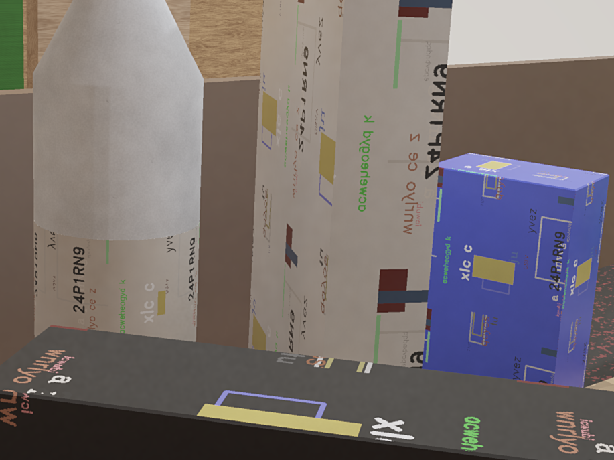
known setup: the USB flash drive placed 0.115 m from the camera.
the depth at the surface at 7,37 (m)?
Depth: 2.898 m.
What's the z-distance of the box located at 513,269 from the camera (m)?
It's about 0.683 m away.
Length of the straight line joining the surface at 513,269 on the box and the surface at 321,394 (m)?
I'd say 0.36 m.
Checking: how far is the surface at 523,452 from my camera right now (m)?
I'd say 0.312 m.
